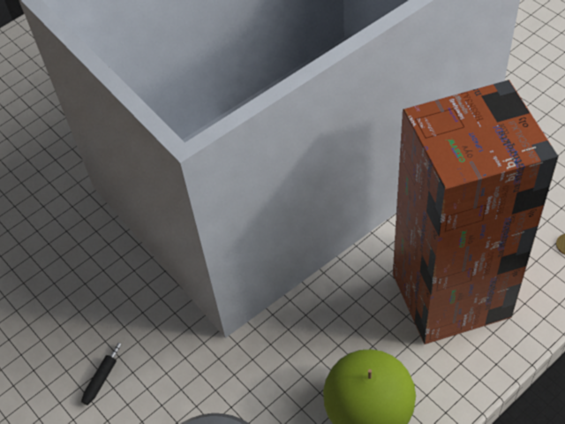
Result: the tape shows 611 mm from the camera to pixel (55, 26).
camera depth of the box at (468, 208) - 559 mm
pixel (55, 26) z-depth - 611 mm
